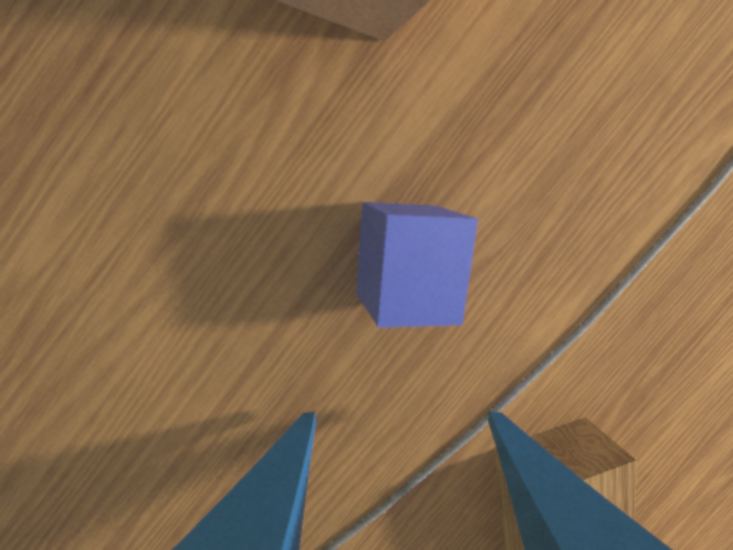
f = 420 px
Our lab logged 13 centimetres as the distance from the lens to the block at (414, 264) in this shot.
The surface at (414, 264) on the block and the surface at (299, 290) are 5 centimetres apart.
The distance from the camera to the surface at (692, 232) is 19.6 centimetres.
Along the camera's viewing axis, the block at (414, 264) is 13 centimetres out.
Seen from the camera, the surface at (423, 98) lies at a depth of 14.9 centimetres.
